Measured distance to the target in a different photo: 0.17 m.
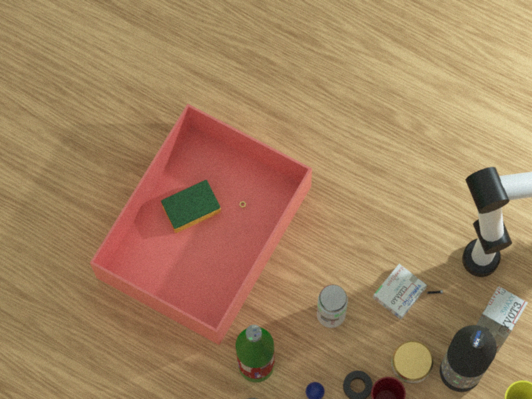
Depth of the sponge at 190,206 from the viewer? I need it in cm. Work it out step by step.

True size ~ 11.1 cm
Opposite edges: (167, 217), (214, 195)
Apparent size = sqrt((214 - 167)**2 + (217 - 195)**2) = 52 px
Focal length ~ 1520 px
Distance = focal length * true size / apparent size = 1520 * 11.1 / 52 = 324.5 cm
